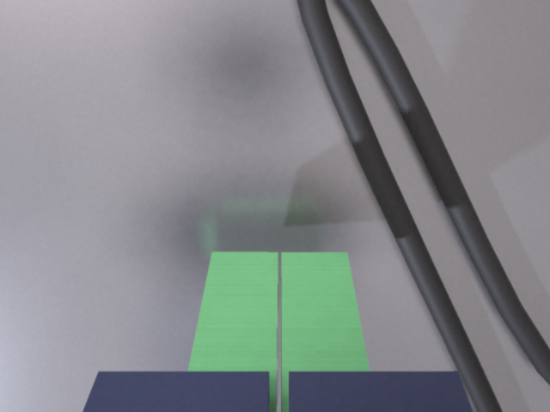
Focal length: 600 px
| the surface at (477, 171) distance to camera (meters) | 0.13 |
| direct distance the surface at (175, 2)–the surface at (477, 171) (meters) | 0.073 |
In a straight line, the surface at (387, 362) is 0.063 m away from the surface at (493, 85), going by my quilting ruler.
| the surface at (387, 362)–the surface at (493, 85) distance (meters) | 0.063 |
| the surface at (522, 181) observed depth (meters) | 0.123 |
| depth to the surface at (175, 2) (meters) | 0.111 |
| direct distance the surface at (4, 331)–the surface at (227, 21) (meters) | 0.077 |
